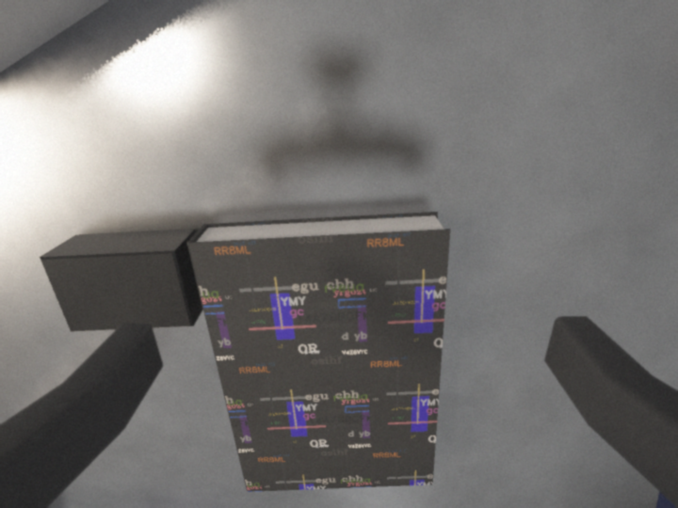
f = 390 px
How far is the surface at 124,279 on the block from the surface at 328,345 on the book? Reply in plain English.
The 3D distance between the surface at 124,279 on the block and the surface at 328,345 on the book comes to 10.7 centimetres.
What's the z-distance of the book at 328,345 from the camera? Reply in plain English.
The distance from the camera to the book at 328,345 is 21 centimetres.
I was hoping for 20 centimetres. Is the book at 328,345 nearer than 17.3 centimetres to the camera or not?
no
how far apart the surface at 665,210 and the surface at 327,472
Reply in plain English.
A straight line from the surface at 665,210 to the surface at 327,472 would be 25 centimetres long.
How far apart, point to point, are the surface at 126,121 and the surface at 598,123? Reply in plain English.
Between the surface at 126,121 and the surface at 598,123, the distance is 22.7 centimetres.
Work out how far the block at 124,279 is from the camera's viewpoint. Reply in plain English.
The distance between the lens and the block at 124,279 is 18.8 centimetres.
